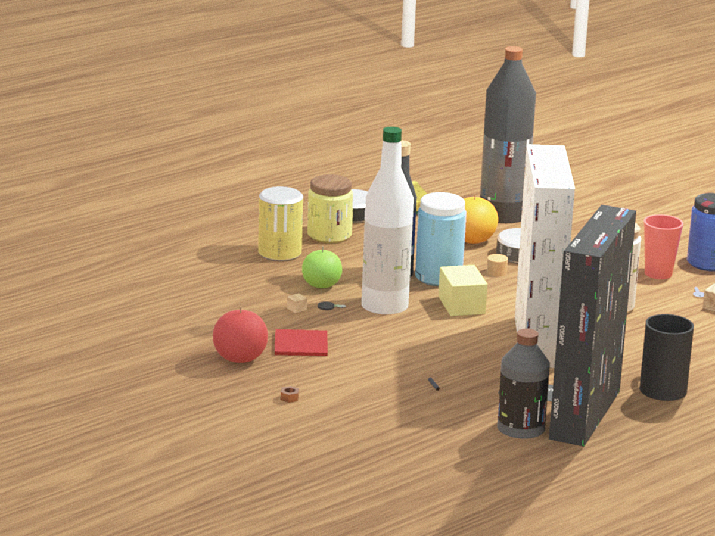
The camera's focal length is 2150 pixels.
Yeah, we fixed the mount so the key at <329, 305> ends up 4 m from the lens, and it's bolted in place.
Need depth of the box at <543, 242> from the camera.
3.7 m.
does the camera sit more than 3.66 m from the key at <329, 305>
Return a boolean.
True
